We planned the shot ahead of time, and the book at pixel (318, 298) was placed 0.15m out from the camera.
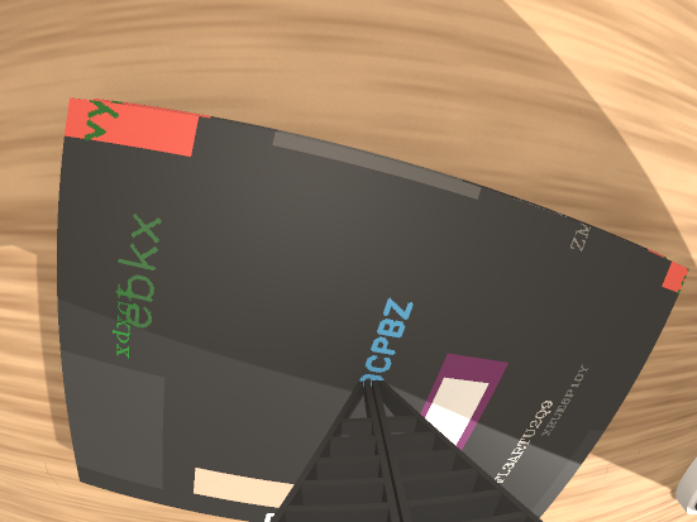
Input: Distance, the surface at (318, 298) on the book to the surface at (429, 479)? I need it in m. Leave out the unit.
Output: 0.073
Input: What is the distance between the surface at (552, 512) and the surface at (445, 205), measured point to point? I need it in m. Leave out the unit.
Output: 0.27
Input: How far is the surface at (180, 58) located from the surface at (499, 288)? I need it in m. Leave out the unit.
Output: 0.15
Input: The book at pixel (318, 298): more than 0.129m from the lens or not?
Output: Yes.
